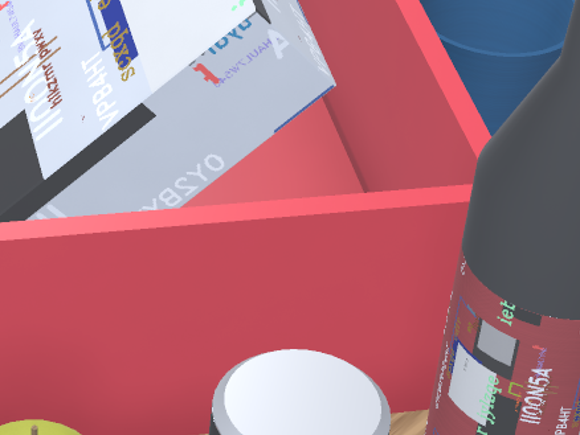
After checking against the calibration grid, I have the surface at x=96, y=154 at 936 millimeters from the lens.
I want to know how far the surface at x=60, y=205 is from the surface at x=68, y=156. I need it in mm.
26
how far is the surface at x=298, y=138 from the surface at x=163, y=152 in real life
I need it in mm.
214
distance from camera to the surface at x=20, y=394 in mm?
927
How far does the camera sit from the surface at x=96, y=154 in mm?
936
